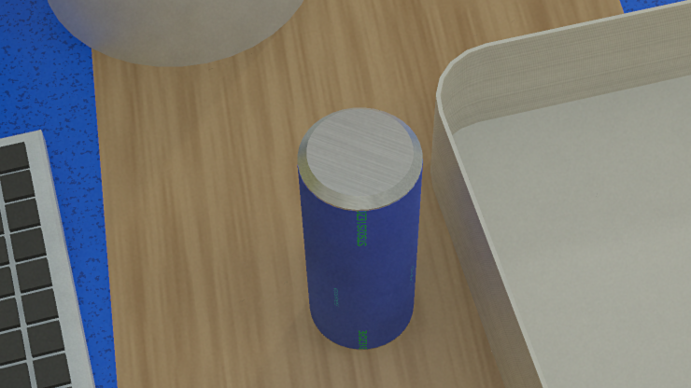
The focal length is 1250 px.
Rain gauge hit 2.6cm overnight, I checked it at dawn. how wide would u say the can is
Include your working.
Distance from the camera ≈ 55.3 cm
Edges: (303, 228), (417, 228)
Apparent span = 417 − 303 = 114 px
True span = distance from the camera × apparent span / focal length = 55.3 × 114 / 1250 = 5.0 cm
